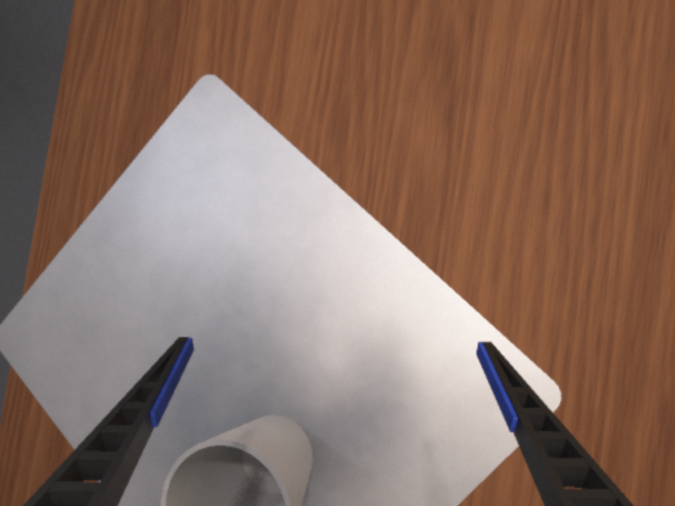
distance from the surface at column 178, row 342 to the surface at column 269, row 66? 255 mm.
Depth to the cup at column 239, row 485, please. 301 mm.
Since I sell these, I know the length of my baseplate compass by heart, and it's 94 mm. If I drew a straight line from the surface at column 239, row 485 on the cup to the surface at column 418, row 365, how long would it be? 148 mm.
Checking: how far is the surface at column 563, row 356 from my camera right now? 272 mm.
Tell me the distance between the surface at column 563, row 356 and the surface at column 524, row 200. 101 mm.
